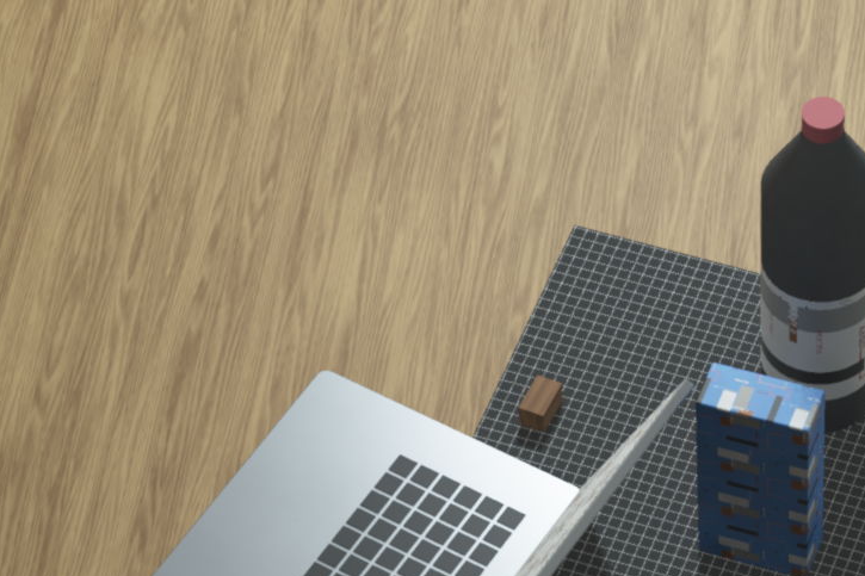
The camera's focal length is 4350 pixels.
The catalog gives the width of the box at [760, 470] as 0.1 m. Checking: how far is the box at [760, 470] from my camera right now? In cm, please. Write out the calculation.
True span ≈ 10.0 cm (your figure)
Edges: (697, 469), (822, 471)
Span in pixels = √((822 - 697)² + (471 - 469)²) = 125 px
Depth = focal length × true span / span in pixels = 4350 × 10.0 / 125 = 348.0 cm
